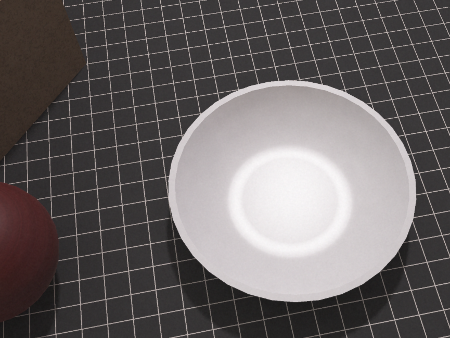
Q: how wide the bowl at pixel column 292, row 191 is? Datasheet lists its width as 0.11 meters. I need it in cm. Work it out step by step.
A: Physical span = 11.0 cm (as stated)
There's nothing to calculate: the width is 11.0 cm.
